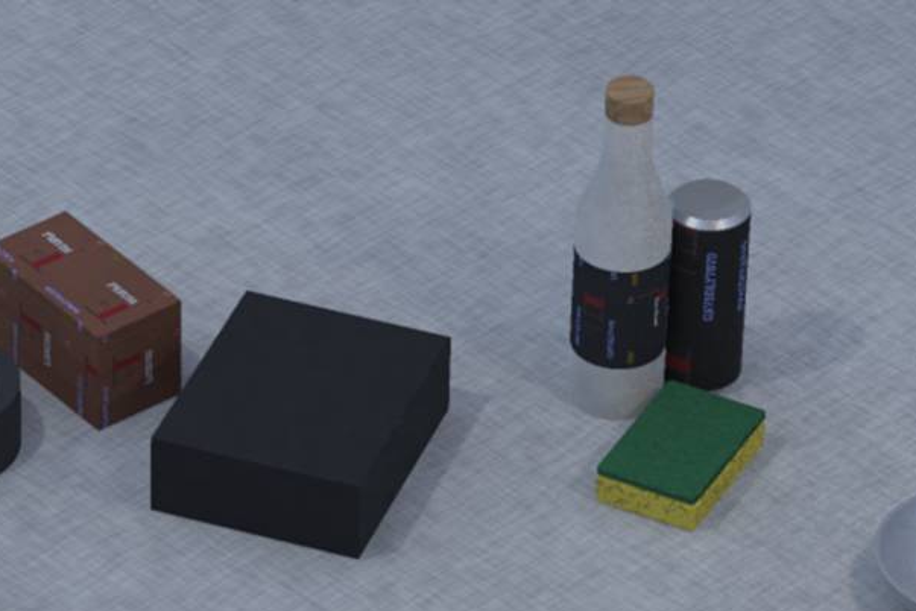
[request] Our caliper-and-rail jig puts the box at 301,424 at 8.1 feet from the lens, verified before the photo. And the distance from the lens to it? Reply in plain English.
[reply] Relative to the camera, the box at 301,424 sits at a depth of 8.1 feet.
